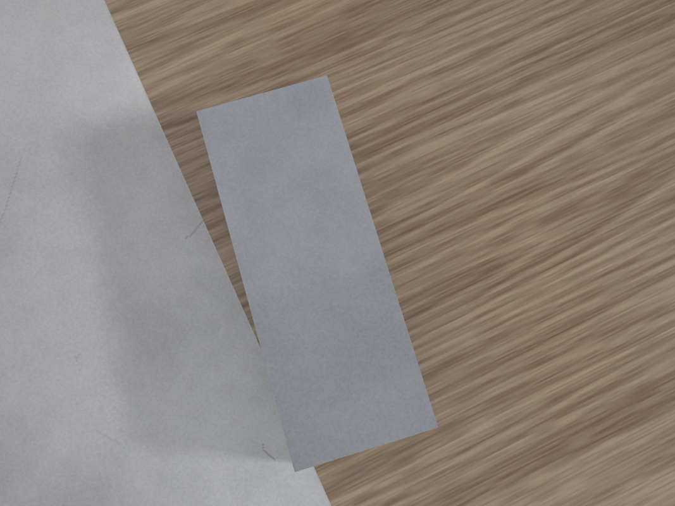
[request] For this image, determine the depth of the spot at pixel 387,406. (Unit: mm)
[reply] 193 mm
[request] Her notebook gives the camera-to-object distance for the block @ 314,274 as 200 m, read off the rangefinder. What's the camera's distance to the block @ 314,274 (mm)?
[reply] It looks closer to 200 mm, so I'd double-check that 200 m.
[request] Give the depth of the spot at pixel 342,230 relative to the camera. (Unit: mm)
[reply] 203 mm
